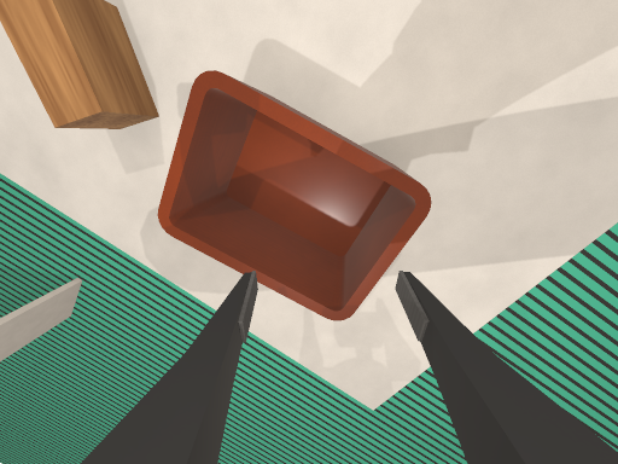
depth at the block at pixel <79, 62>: 16.2 cm.
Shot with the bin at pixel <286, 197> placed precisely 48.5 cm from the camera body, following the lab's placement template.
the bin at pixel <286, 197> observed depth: 48.5 cm.
